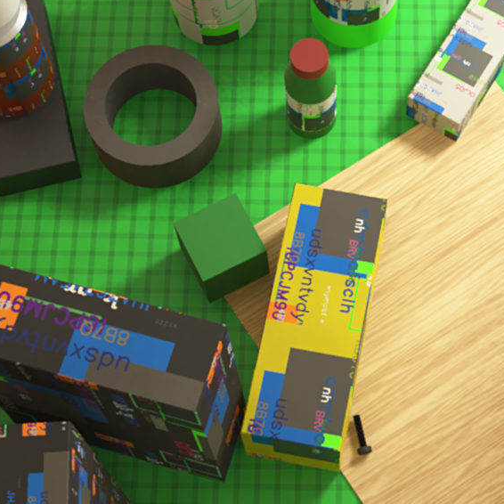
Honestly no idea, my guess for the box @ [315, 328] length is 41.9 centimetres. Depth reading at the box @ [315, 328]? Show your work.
Actual size ~ 21.0 cm
Edges: (288, 461), (339, 191)
Size in pixels = sqrt((339 - 288)**2 + (461 - 191)**2) = 275 px
Focal length ~ 1400 px
Distance = focal length * actual size / size in pixels = 1400 * 21.0 / 275 = 106.9 cm
